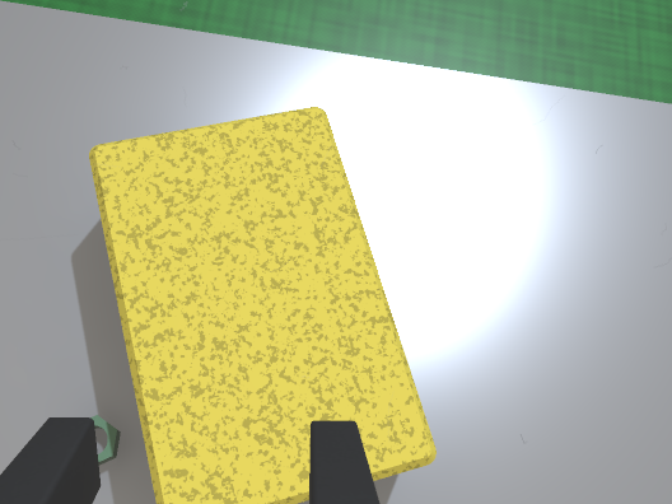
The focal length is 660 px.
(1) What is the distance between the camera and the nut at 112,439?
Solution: 18.7 cm
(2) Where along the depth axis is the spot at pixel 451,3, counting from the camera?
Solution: 27.7 cm
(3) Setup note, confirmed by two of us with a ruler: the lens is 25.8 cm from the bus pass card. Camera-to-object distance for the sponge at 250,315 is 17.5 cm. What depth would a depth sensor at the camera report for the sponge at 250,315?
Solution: 17.5 cm
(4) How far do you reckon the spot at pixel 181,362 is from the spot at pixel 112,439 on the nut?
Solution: 4.1 cm
